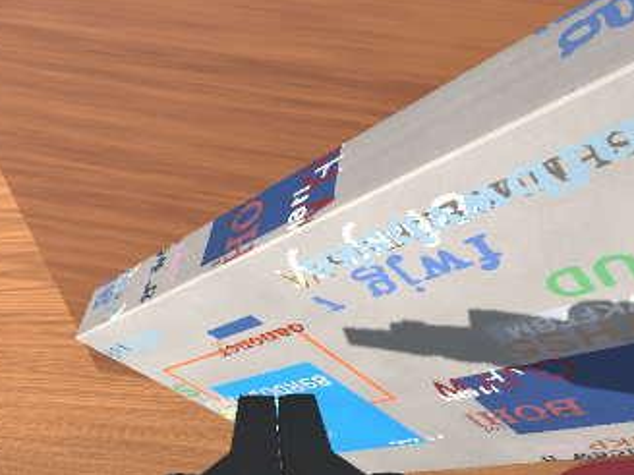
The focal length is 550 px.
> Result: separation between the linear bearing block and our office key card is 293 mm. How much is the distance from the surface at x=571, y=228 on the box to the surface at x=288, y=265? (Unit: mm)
62 mm
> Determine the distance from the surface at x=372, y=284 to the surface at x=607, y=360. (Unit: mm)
68 mm
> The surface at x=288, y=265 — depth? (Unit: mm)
140 mm
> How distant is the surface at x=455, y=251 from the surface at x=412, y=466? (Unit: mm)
150 mm
